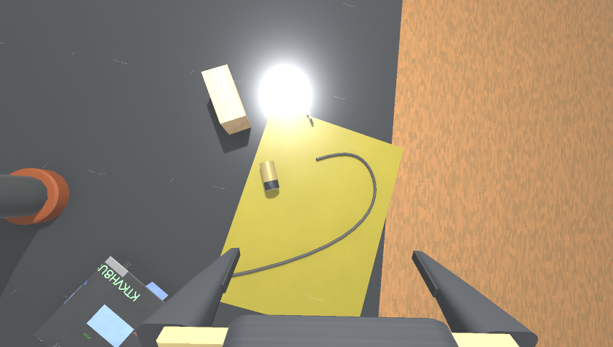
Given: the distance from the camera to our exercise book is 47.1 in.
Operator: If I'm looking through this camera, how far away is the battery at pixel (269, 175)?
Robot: Approx. 15.9 in.
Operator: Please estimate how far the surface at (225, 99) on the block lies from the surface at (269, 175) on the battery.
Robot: Approx. 5.6 in.
